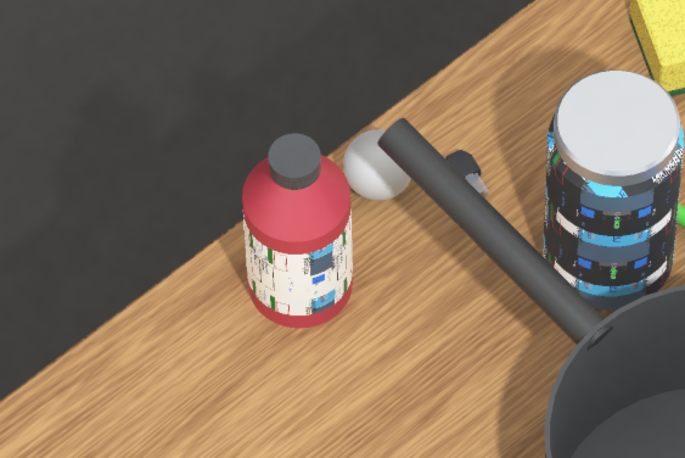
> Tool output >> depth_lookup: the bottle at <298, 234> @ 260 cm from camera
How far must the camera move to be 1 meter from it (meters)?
1.6 meters
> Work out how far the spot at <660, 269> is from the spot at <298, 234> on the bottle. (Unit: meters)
0.22 meters
